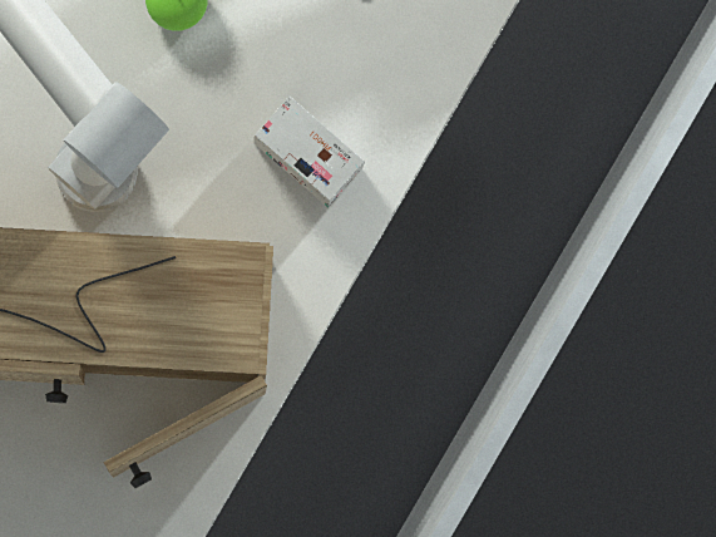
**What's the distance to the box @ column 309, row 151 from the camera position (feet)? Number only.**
15.4

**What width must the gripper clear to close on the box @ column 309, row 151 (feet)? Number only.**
0.2

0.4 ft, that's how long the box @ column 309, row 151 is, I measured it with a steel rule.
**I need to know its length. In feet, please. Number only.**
0.4

